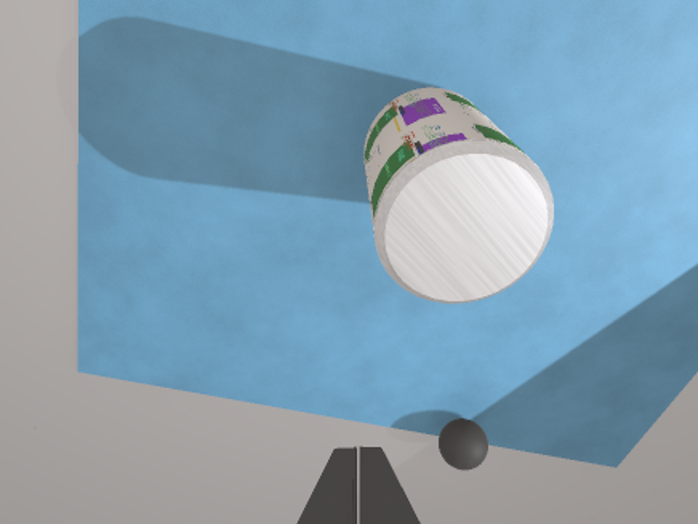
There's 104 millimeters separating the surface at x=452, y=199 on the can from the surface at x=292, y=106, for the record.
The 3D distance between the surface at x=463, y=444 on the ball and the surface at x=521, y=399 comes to 51 millimeters.
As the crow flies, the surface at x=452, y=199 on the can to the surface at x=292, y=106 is 104 millimeters.
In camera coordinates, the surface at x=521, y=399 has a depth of 315 millimeters.
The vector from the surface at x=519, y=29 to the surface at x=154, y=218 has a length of 189 millimeters.
